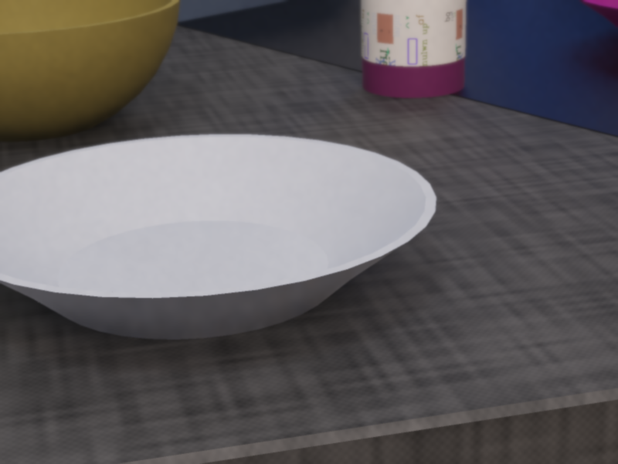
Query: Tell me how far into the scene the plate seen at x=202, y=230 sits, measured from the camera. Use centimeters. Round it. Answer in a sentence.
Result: The plate seen at x=202, y=230 sits 40 centimeters from the camera.
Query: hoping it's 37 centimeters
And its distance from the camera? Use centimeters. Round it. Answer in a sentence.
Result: The distance from the camera to the plate seen at x=202, y=230 is 40 centimeters.
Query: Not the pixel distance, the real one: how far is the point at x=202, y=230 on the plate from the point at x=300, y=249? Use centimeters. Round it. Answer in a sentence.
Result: As the crow flies, the point at x=202, y=230 on the plate to the point at x=300, y=249 is 4 centimeters.
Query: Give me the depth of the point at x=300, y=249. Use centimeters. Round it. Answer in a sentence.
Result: The point at x=300, y=249 is at a depth of 38 centimeters.
